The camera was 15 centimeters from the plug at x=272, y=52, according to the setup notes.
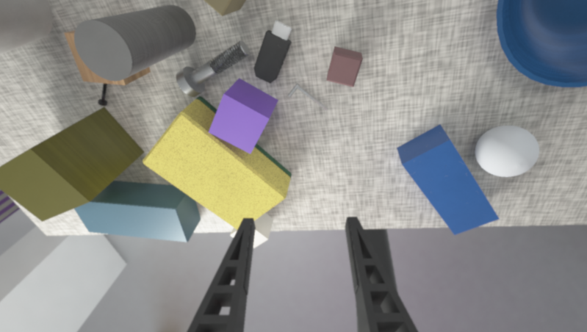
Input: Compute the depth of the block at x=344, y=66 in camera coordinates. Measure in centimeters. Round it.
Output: 14 centimeters
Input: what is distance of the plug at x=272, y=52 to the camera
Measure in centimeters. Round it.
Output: 15 centimeters
